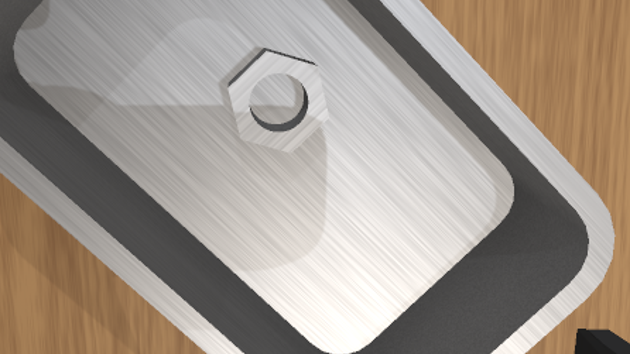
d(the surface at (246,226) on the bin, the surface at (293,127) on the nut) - 5 cm
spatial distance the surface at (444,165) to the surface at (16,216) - 16 cm
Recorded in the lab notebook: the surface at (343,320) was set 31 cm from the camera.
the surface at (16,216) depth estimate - 29 cm
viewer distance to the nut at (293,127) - 27 cm
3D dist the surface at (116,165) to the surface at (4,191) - 4 cm
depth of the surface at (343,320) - 31 cm
